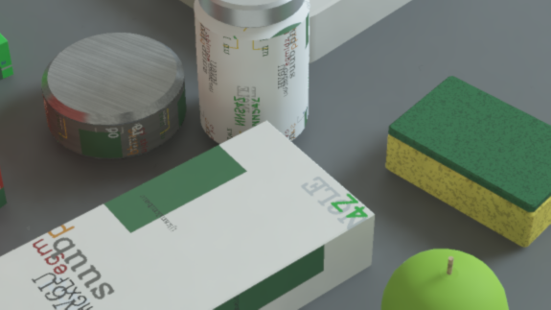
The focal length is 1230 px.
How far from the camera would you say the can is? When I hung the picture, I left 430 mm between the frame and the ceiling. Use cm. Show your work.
True size ≈ 8.2 cm
Edges: (44, 100), (184, 91)
Apparent size = √((184 − 44)² + (100 − 91)²) = 140 px
Distance = focal length × true size / apparent size = 1230 × 8.2 / 140 = 72.0 cm
